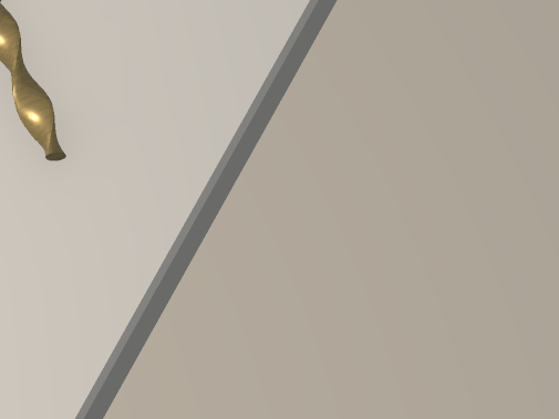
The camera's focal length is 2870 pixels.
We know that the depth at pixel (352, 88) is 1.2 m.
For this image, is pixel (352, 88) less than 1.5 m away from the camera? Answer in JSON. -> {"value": true}
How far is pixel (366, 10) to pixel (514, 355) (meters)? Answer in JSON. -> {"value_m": 0.16}
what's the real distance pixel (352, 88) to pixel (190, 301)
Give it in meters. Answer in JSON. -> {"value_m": 0.11}
